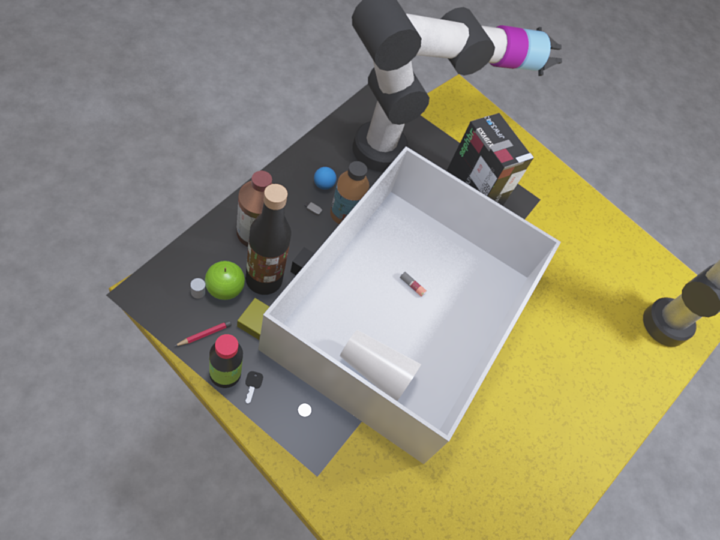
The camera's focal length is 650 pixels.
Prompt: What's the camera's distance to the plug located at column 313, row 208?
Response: approximately 114.1 cm

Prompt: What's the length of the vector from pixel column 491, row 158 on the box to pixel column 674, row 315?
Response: approximately 41.1 cm

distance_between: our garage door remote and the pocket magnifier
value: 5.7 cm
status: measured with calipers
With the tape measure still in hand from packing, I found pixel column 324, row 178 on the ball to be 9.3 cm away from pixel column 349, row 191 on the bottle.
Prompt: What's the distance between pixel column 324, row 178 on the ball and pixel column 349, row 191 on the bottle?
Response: 9.3 cm

